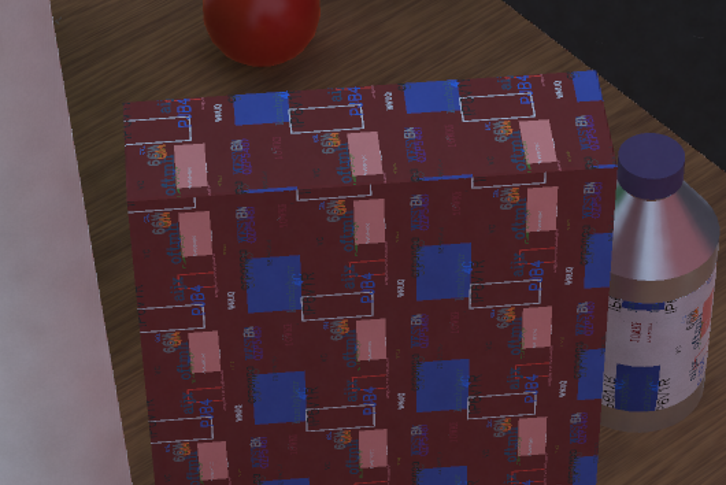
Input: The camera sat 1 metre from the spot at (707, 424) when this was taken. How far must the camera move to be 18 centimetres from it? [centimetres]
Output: It works out to 82 centimetres.
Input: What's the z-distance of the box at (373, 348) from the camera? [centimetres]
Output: That's 84.5 centimetres.
